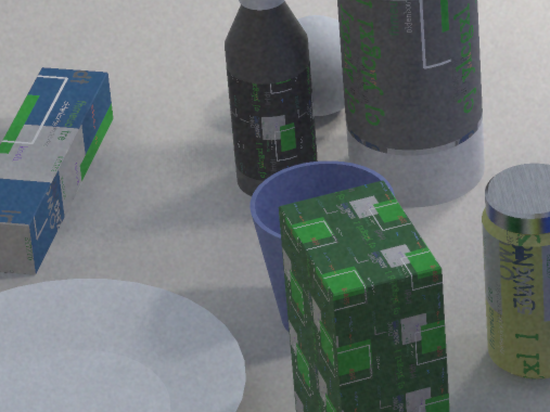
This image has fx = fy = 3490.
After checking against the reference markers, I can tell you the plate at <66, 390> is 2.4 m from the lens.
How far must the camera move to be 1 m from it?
1.4 m
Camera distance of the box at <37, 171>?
2.55 m
